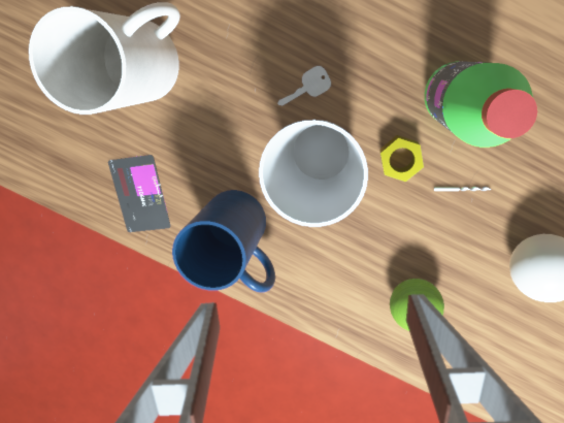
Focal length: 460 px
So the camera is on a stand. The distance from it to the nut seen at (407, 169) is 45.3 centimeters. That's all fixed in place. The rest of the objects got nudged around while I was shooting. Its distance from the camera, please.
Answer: 45.3 centimeters
